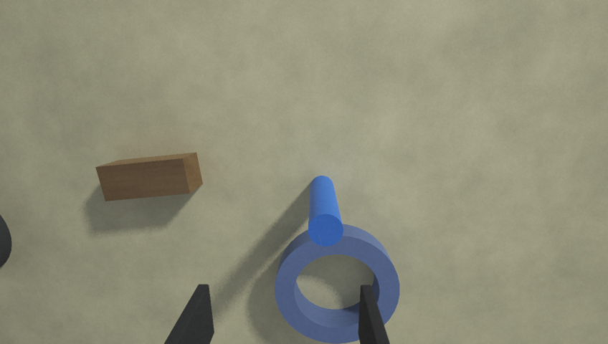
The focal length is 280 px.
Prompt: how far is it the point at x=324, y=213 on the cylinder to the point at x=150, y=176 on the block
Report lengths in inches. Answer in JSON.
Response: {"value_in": 5.9}

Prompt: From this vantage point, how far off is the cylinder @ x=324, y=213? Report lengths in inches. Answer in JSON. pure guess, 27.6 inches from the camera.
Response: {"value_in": 6.6}

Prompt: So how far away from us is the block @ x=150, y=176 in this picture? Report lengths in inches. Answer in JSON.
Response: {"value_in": 9}

